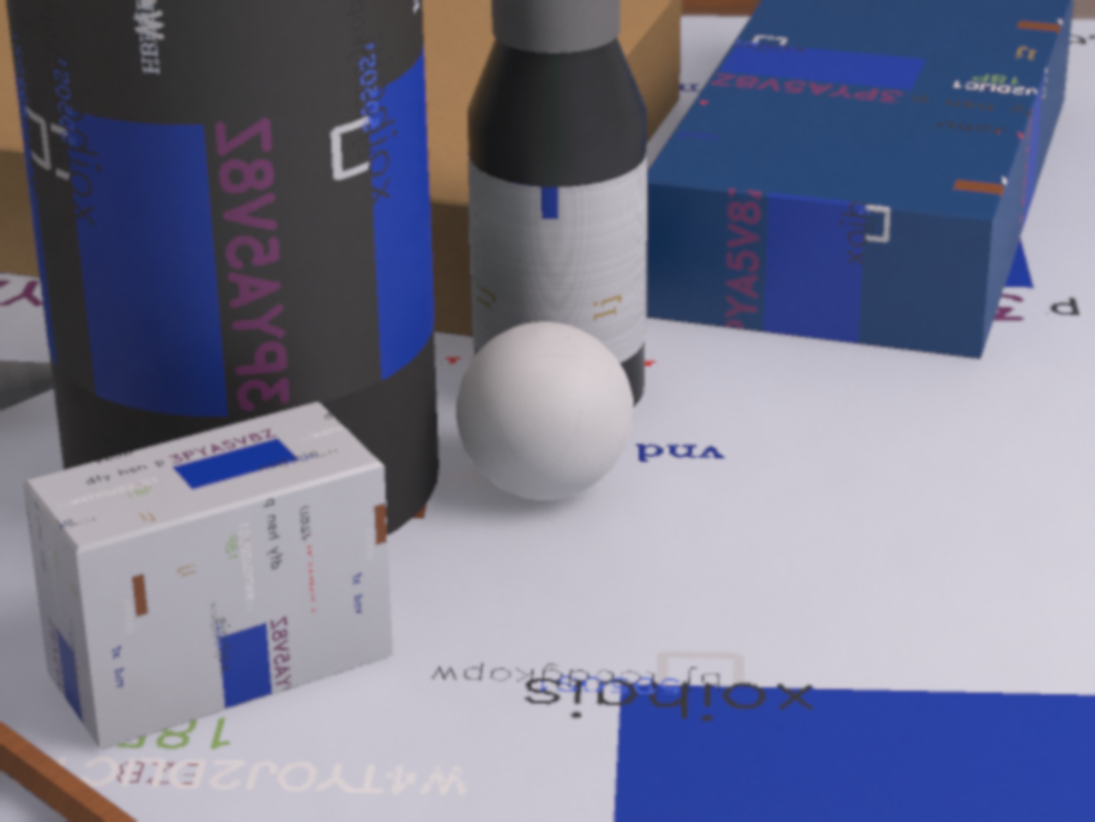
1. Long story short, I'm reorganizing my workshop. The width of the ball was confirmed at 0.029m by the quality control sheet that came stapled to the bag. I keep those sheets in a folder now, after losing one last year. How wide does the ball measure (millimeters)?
29 mm
